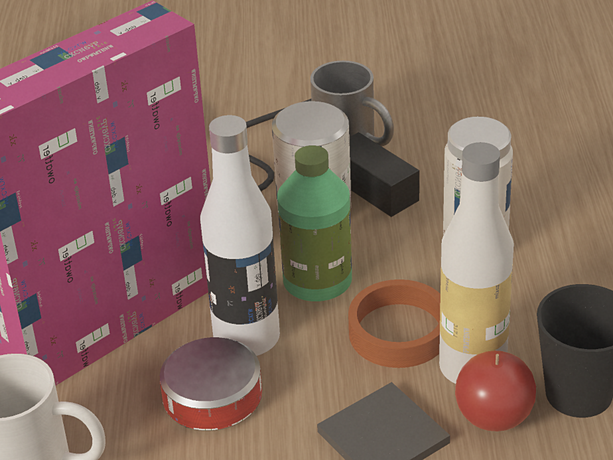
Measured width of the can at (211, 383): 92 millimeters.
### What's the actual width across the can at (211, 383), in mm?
92

